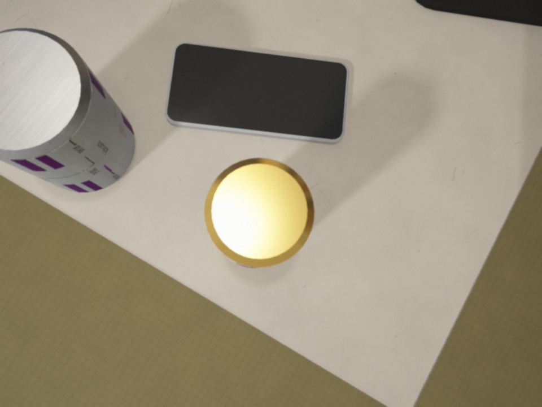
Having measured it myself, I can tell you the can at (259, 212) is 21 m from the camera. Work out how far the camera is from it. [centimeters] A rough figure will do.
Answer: That 21 m doesn't fit this picture. I'd estimate 21 cm.
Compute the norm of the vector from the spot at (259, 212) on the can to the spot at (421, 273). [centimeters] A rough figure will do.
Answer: The distance is about 19 cm.
